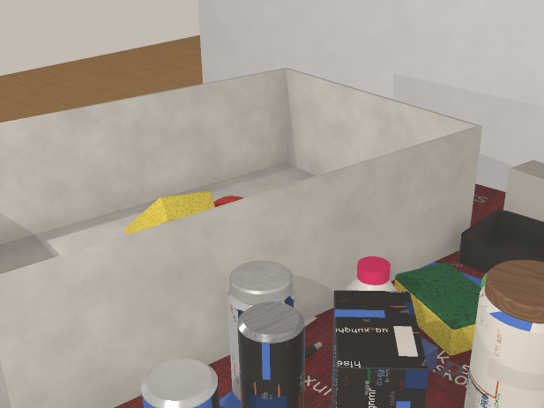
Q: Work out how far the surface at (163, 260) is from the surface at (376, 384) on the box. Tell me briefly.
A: 25.3 cm or so.
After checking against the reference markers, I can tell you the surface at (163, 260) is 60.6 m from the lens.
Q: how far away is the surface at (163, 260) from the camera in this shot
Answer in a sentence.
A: I think there's been a mix-up: it looks like 60.6 cm, not 60.6 m.
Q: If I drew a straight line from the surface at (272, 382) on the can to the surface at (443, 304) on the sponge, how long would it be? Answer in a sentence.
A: My estimate is 26.3 cm.
